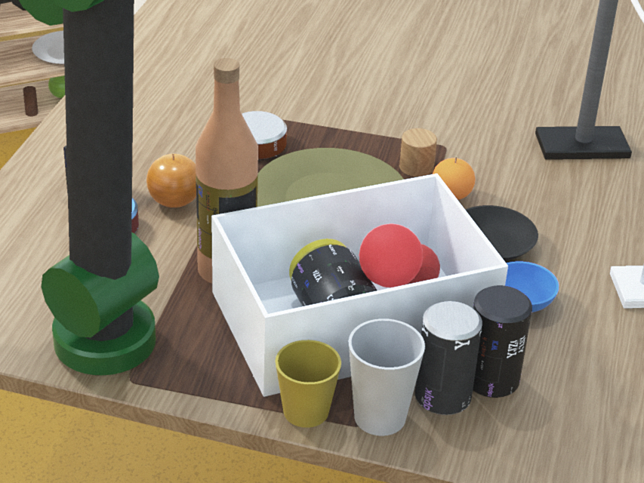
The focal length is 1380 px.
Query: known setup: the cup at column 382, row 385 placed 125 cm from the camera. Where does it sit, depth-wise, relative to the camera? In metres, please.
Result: 1.25m
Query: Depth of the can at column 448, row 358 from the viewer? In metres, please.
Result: 1.28m
